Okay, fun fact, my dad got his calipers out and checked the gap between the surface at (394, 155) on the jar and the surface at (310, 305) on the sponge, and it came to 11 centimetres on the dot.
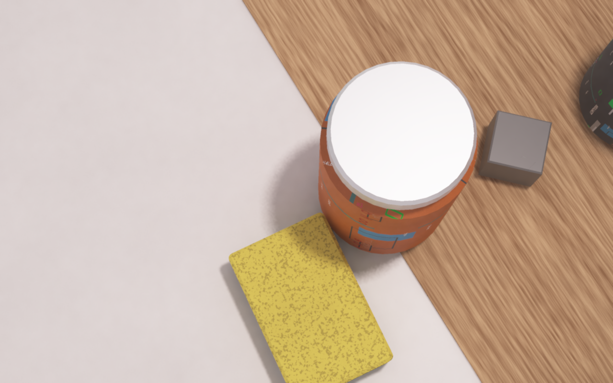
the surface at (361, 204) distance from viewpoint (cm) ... 41.1
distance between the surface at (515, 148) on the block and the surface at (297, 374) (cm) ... 15.6
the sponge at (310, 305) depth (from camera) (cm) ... 47.8
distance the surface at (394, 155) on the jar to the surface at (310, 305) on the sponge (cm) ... 11
